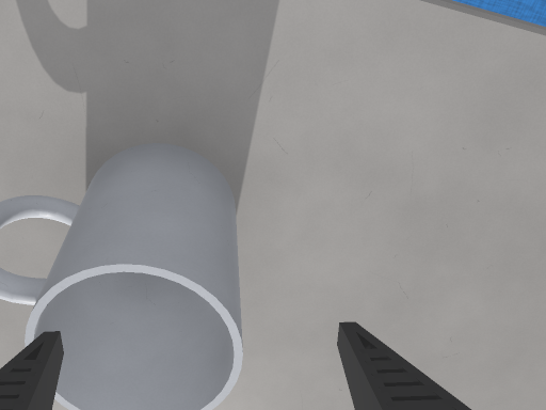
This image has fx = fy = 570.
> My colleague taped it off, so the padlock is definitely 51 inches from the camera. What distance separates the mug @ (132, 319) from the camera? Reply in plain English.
The mug @ (132, 319) sits about 10.1 inches away.
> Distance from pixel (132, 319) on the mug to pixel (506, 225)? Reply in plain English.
7.4 inches
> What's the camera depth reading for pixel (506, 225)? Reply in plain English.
The camera is 11.8 inches from pixel (506, 225).
